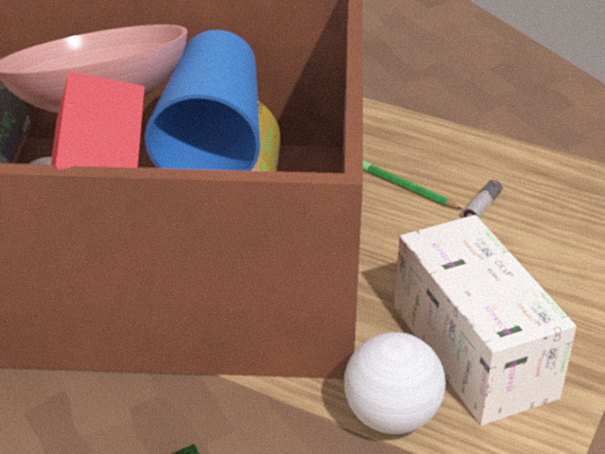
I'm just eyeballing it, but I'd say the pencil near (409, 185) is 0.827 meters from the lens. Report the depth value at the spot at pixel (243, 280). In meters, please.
0.716
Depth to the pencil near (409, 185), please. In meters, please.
0.943
